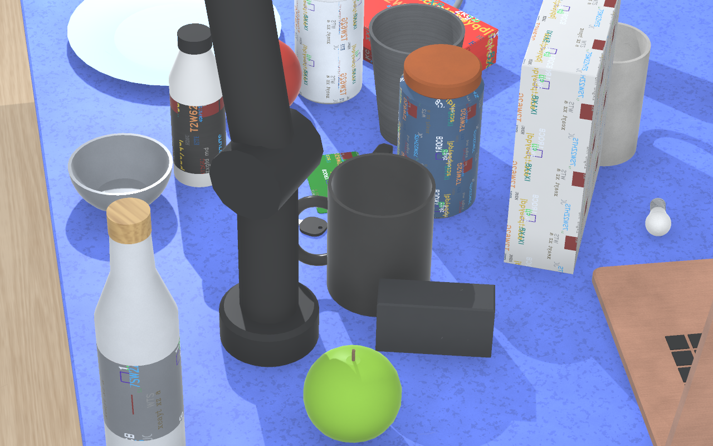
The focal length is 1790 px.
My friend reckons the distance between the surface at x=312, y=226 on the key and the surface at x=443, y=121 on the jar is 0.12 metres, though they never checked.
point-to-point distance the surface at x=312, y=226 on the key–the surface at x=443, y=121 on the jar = 0.15 metres
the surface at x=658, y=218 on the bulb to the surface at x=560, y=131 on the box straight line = 0.17 metres
